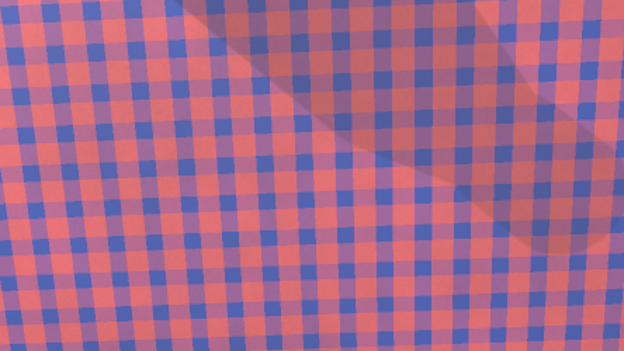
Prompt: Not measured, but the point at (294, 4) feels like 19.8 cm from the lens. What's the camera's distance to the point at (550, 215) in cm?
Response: 25.4 cm

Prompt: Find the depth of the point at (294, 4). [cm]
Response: 23.3 cm

